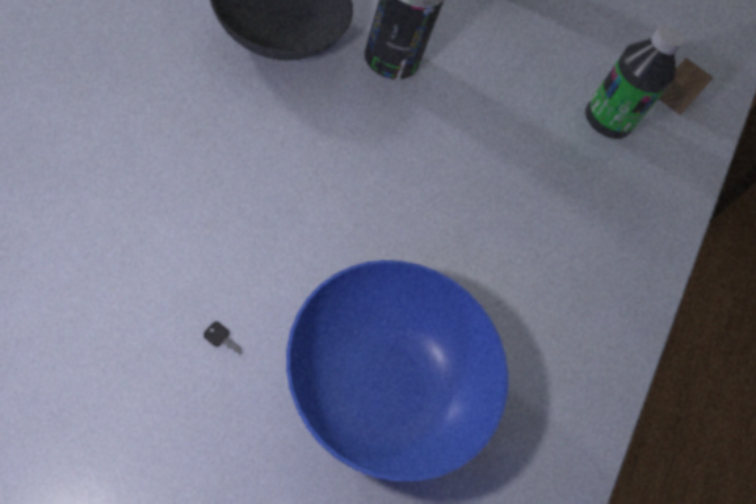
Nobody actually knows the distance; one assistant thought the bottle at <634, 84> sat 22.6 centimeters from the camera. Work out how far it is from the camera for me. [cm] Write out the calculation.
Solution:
Actual span ≈ 14.7 cm
Edges: (596, 131), (676, 30)
Apparent span = √((676 − 596)² + (131 − 30)²) = 129 px
Focal length ≈ 750 px
Distance = focal length × actual span ÷ apparent span = 750 × 14.7 ÷ 129 = 85.5 cm
